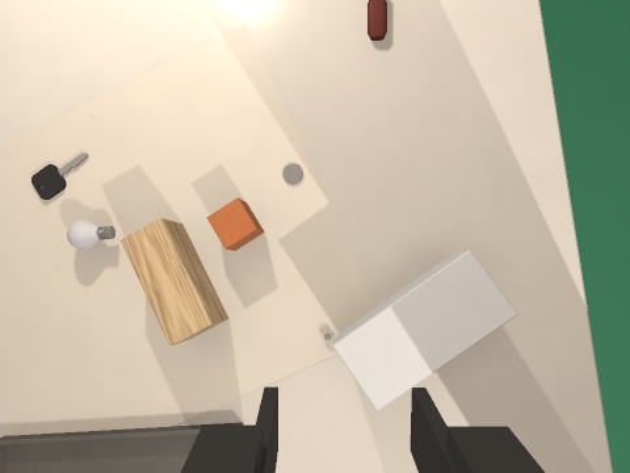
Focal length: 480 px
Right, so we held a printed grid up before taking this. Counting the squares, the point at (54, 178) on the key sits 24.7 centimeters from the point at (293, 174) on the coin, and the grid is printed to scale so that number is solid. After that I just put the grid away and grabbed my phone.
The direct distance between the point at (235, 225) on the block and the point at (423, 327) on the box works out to 18.7 centimeters.
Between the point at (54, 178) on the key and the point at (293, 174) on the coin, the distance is 24.7 centimeters.
